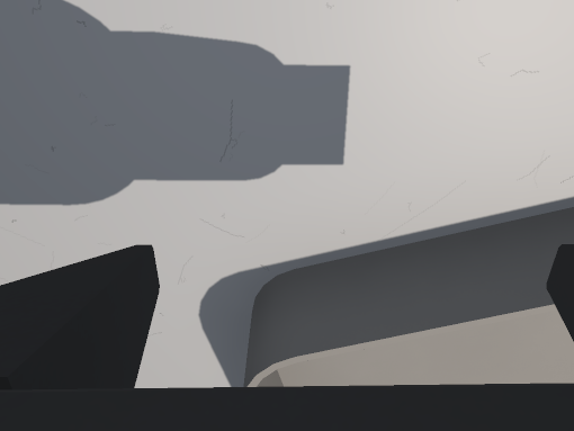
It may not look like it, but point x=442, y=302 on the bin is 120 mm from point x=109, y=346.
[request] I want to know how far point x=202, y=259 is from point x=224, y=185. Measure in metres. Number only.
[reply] 0.038
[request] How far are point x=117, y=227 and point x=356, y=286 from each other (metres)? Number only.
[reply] 0.1
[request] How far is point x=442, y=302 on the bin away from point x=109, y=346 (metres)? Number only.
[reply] 0.12
